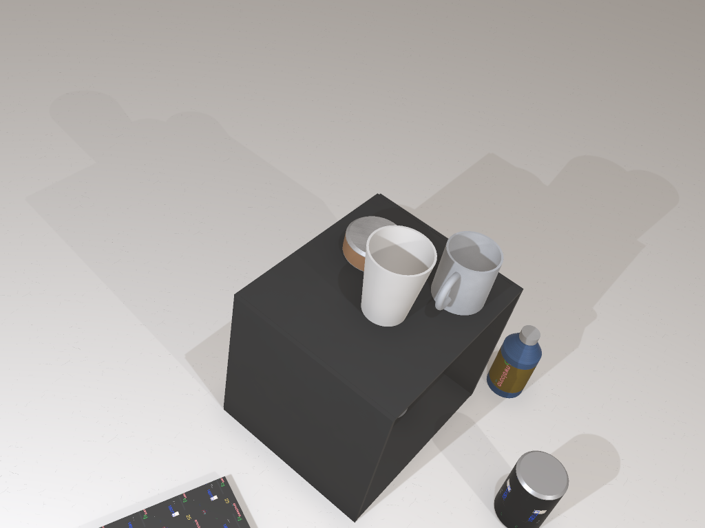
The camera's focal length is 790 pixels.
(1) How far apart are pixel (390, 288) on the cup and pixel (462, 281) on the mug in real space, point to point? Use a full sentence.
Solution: Measured in 3D, the distance from pixel (390, 288) on the cup to pixel (462, 281) on the mug is 0.11 m.
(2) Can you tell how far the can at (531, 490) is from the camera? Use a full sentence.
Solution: The distance from the camera to the can at (531, 490) is 1.056 m.
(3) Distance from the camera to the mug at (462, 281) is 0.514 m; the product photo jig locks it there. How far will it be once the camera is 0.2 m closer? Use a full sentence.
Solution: Going by the figure you gave, it's 0.314 m.
